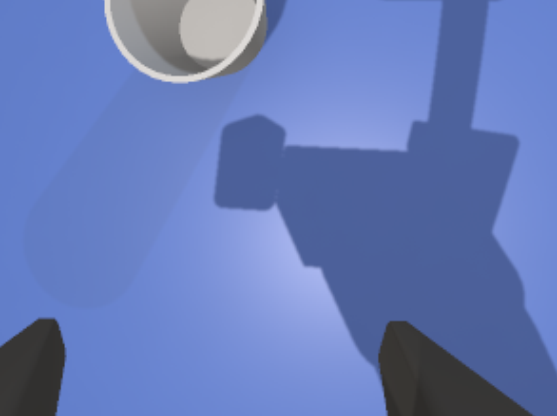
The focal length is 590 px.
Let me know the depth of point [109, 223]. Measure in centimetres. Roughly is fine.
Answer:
37 centimeters
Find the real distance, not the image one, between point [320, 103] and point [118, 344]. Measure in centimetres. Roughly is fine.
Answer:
20 centimeters
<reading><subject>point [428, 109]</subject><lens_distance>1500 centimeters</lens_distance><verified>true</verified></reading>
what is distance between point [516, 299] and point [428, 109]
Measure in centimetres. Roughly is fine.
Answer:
11 centimeters
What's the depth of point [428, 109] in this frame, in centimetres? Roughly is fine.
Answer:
1500 centimeters can't be right. It looks like about 34 centimeters.
